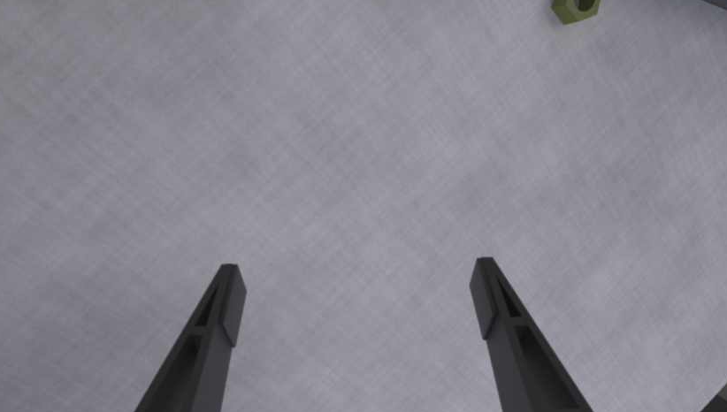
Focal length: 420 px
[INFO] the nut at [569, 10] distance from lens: 165 mm
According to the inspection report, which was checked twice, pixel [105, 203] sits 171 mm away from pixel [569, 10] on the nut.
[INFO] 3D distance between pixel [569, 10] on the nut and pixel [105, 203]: 171 mm
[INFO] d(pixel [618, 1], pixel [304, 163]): 140 mm
